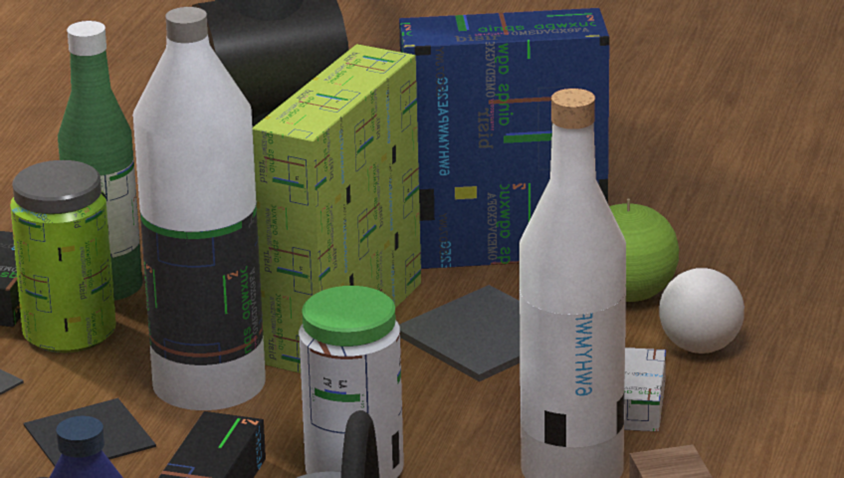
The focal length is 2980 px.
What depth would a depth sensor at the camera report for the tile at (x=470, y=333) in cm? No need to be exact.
238 centimeters
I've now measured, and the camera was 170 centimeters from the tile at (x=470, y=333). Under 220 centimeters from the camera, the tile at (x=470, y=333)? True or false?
true
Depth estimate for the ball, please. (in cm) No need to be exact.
165 centimeters
